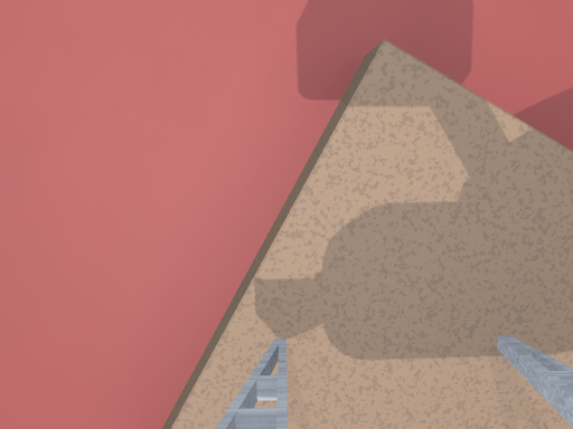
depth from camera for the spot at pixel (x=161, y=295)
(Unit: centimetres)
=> ~17.8 cm
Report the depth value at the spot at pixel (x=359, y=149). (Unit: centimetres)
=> ~13.9 cm
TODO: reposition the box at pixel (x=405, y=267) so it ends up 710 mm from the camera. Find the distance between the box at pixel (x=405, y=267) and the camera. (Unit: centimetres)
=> ~14.7 cm
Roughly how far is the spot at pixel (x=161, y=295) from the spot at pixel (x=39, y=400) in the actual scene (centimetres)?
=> ~7.3 cm
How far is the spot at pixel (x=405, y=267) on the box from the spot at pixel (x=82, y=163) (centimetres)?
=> ~13 cm
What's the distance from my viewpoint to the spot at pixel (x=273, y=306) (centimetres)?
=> ~14.8 cm
